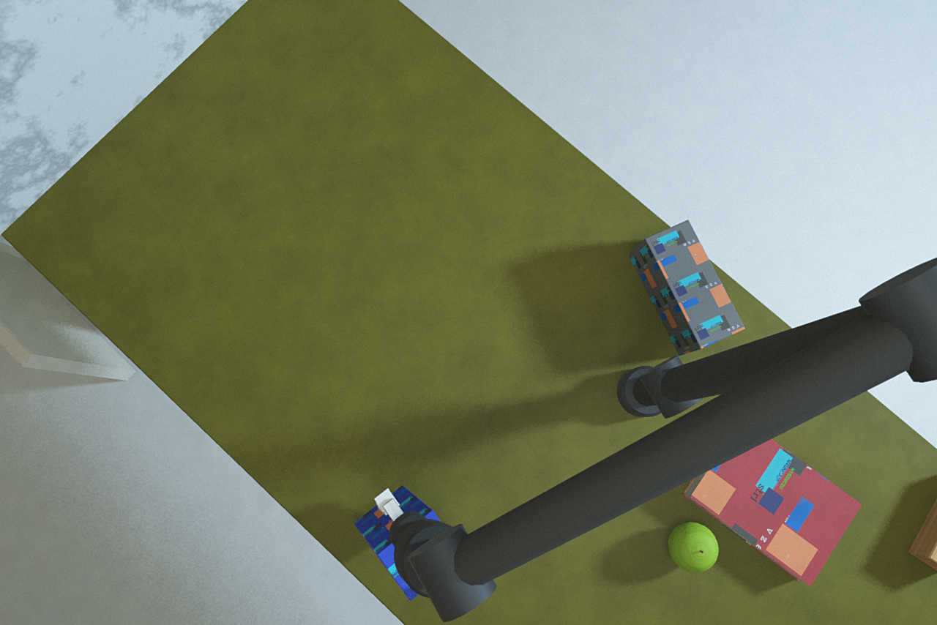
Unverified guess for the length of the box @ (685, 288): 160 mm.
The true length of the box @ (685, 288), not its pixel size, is 159 mm.
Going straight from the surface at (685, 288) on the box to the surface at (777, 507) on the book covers 313 mm.
